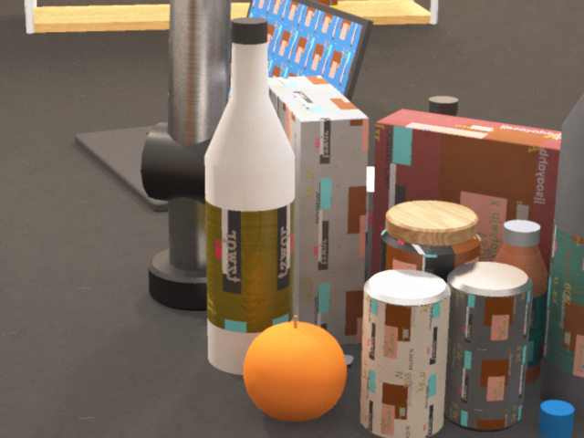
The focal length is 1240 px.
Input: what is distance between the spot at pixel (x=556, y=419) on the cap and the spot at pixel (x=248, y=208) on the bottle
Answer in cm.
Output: 29.7 cm.
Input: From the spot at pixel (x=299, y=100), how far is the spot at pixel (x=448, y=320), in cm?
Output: 27.3 cm.
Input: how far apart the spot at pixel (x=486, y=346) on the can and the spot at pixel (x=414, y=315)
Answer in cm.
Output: 7 cm.
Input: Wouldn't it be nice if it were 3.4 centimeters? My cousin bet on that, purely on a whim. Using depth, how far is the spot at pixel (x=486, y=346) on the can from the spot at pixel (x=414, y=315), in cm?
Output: 7 cm.
